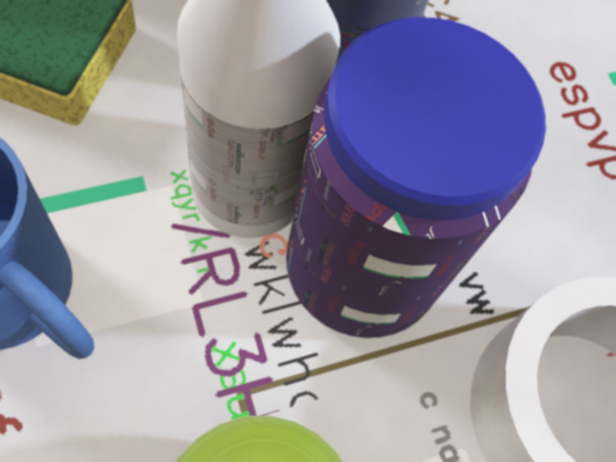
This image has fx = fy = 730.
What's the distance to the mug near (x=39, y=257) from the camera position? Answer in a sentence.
The z-distance from the camera to the mug near (x=39, y=257) is 292 mm.
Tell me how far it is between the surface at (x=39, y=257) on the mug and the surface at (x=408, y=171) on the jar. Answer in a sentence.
From the surface at (x=39, y=257) on the mug to the surface at (x=408, y=171) on the jar it is 157 mm.
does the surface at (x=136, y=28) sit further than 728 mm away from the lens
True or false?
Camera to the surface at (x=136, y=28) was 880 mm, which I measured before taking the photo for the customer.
true
